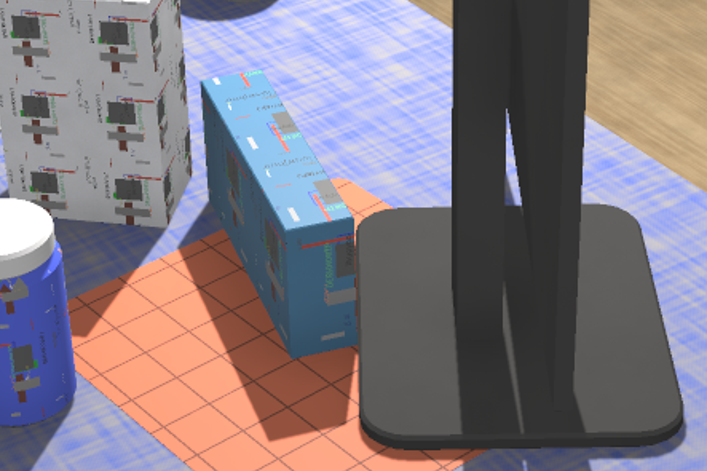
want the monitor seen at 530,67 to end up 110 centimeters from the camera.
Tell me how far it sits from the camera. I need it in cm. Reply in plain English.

Depth: 91 centimeters.

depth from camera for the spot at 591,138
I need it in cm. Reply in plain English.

Looks like 132 centimeters.

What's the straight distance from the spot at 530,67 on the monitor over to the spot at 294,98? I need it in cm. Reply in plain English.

Roughly 48 centimeters in a straight line.

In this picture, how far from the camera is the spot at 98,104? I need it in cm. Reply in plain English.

Looks like 120 centimeters.

